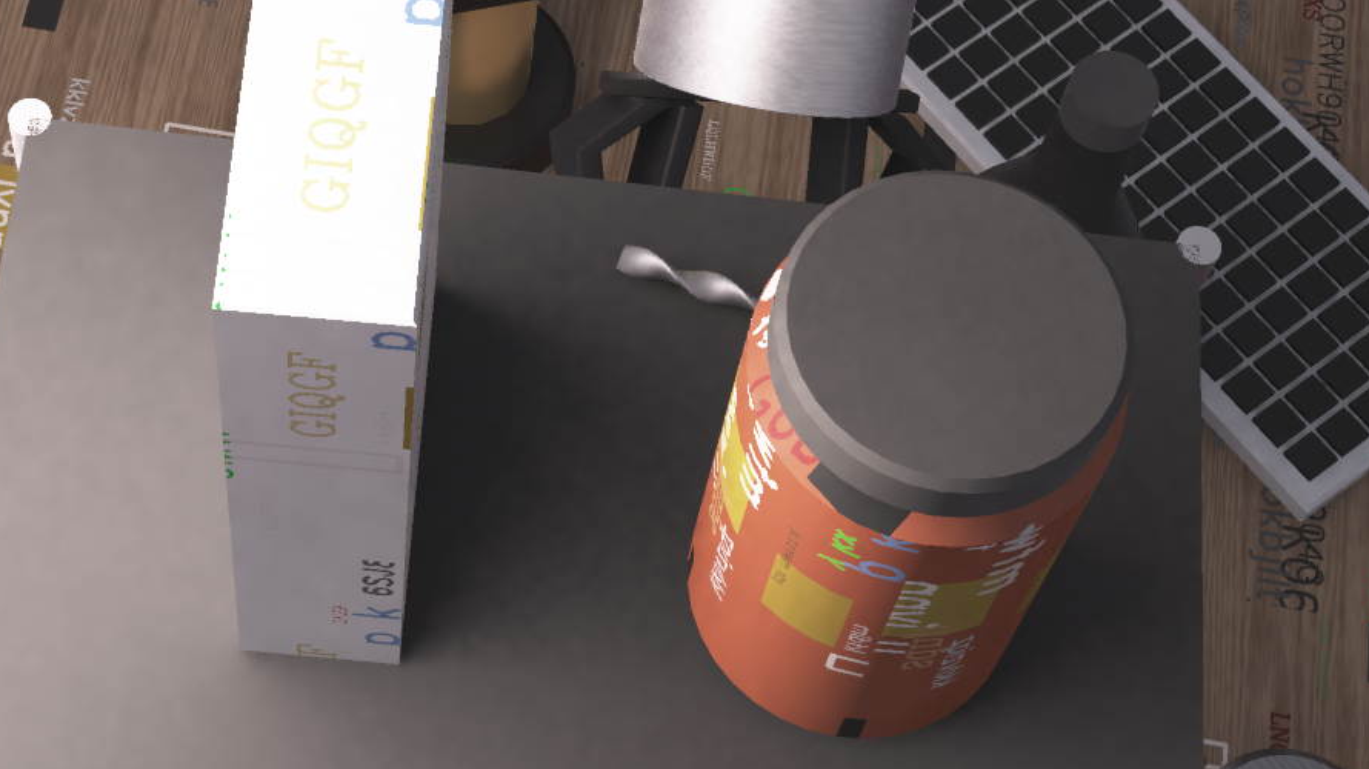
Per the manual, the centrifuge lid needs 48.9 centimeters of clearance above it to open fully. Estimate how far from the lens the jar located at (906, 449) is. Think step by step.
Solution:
True size ≈ 7.0 cm
Edge pixels: (740, 362), (1063, 543)
Size in the image = sqrt((1063 - 740)^2 + (543 - 362)^2) = 370 px
Focal length ≈ 3020 px
Distance from the camera = focal length * true size / size in the image = 3020 * 7.0 / 370 = 57.1 cm
